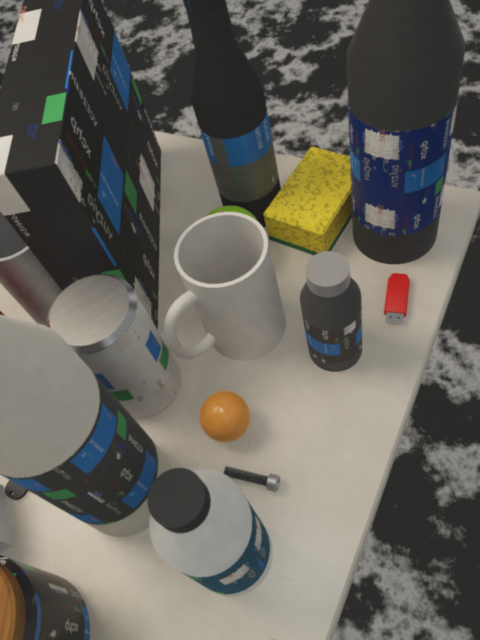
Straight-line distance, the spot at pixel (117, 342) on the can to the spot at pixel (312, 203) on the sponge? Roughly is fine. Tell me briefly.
About 24 cm.
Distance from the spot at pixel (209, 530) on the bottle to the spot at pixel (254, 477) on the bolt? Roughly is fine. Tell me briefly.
13 cm
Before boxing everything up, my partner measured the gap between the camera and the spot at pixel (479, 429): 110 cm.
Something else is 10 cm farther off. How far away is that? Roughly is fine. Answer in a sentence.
That would be 120 cm.
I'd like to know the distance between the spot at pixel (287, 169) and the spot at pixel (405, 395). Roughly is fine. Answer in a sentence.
I get 29 cm.
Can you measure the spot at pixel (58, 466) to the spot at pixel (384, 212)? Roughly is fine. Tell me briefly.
32 cm
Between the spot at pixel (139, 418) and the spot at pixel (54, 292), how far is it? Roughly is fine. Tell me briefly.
Straight line: 14 cm.
